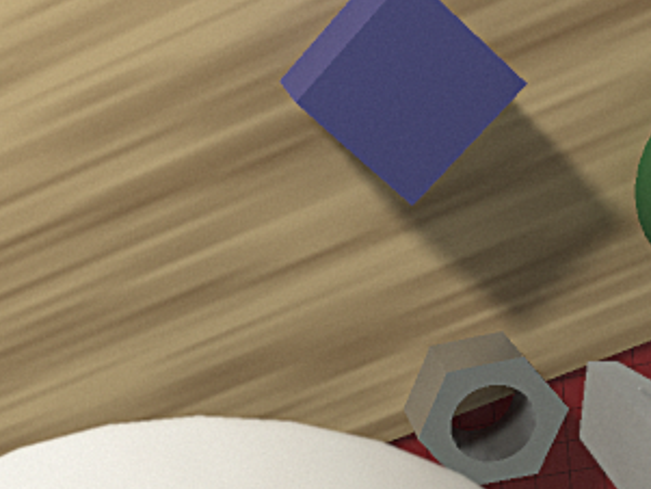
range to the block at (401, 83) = 0.211 m.
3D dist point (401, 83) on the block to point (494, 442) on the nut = 0.103 m.
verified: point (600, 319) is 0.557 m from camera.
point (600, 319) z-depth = 0.557 m.
